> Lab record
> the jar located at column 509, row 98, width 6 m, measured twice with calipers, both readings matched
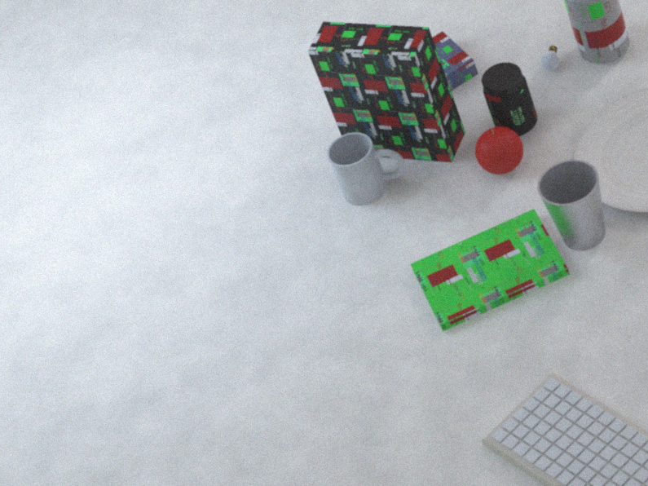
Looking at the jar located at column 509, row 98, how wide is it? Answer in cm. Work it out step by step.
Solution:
6 m can't be right, so I'll go by the picture.
Distance from the camera ≈ 325.6 cm
Opposite edges: (487, 106), (529, 92)
Span in pixels = √((529 - 487)² + (106 - 92)²) = 44 px
Focal length ≈ 2350 px
Physical span = distance from the camera × span in pixels / focal length = 325.6 × 44 / 2350 = 6.1 cm
